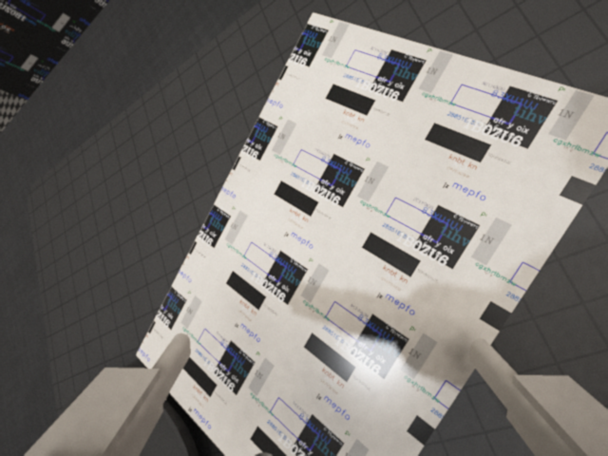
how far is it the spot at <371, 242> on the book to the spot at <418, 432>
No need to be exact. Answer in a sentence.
Taking depth into account, the spot at <371, 242> on the book and the spot at <418, 432> are 3 inches apart.
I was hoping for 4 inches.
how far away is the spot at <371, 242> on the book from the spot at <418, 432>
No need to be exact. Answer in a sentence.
From the spot at <371, 242> on the book to the spot at <418, 432> it is 3 inches.
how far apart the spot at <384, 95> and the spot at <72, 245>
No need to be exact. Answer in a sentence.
Measured in 3D, the distance from the spot at <384, 95> to the spot at <72, 245> is 11 inches.
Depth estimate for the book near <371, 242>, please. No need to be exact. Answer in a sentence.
Seen from the camera, the book near <371, 242> lies at a depth of 7 inches.
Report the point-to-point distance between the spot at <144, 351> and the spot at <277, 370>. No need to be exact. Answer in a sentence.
Taking depth into account, the spot at <144, 351> and the spot at <277, 370> are 4 inches apart.
